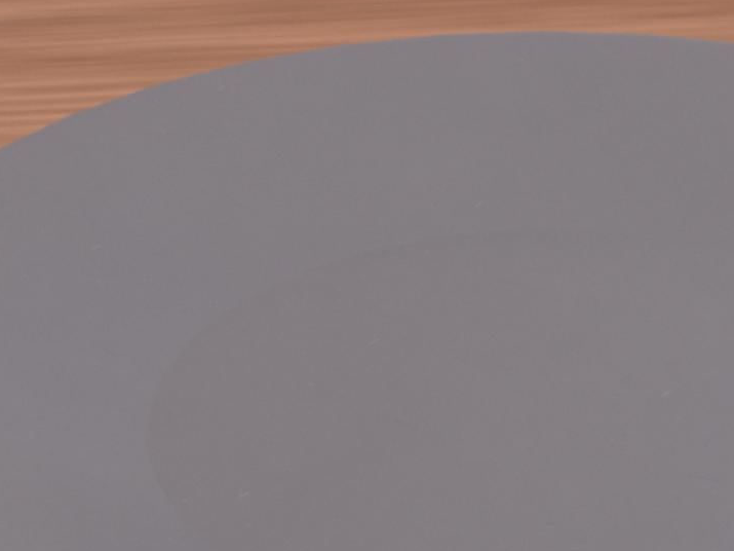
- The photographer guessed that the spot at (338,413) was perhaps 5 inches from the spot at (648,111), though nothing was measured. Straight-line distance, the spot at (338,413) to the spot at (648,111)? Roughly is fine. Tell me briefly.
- As the crow flies, the spot at (338,413) to the spot at (648,111) is 4 inches.
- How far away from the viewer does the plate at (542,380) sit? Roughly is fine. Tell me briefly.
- The camera sees the plate at (542,380) at a depth of 16 inches.
